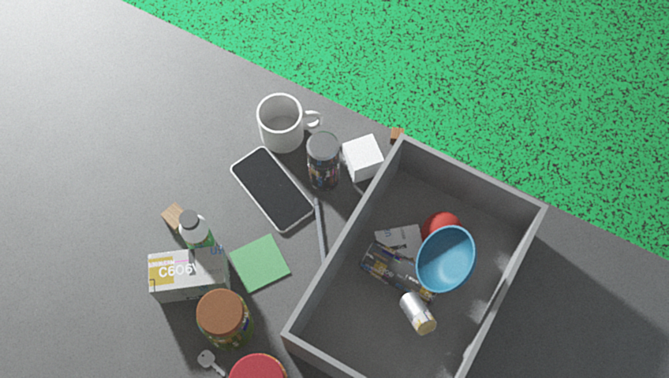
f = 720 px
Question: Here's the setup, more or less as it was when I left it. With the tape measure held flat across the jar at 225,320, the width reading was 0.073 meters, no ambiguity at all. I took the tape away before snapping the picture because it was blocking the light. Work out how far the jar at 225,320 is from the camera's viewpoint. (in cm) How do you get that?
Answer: Physical size = 7.3 cm (as stated)
Edges: (202, 331), (247, 309)
Size in the image = sqrt((247 - 202)^2 + (331 - 309)^2) = 50 px
Depth = focal length * physical size / size in the image = 720 * 7.3 / 50 = 105.1 cm
